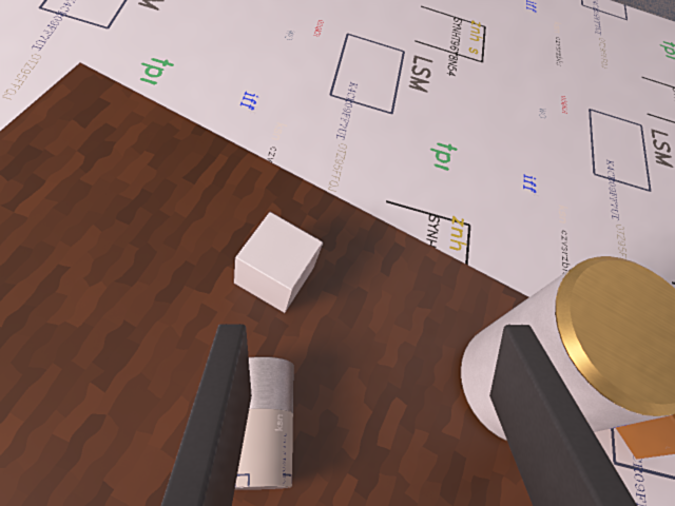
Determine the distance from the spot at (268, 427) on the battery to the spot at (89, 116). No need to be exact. 24 cm.
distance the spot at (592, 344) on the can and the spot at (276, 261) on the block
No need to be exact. 16 cm.
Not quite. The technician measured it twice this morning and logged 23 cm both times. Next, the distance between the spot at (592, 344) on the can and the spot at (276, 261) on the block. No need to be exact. 23 cm.
